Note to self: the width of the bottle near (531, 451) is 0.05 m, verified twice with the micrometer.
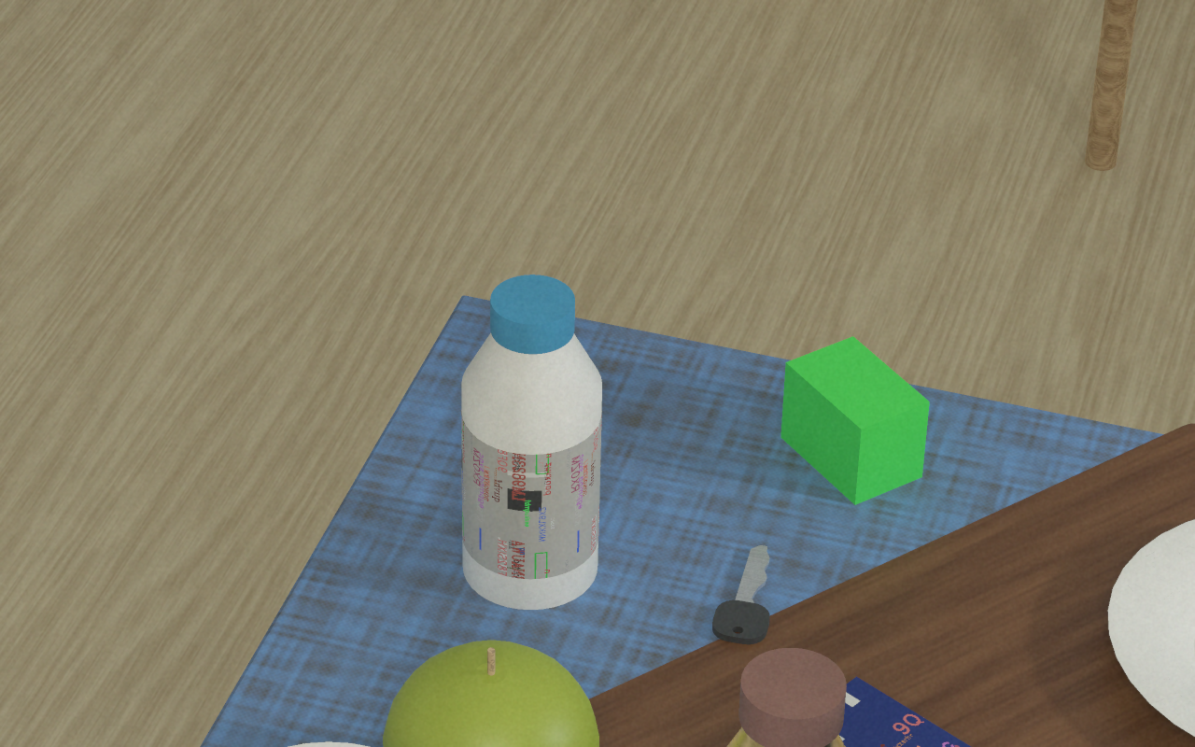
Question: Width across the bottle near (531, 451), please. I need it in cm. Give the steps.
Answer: Physical span = 5.0 cm, as given
So the width is 5.0 cm.
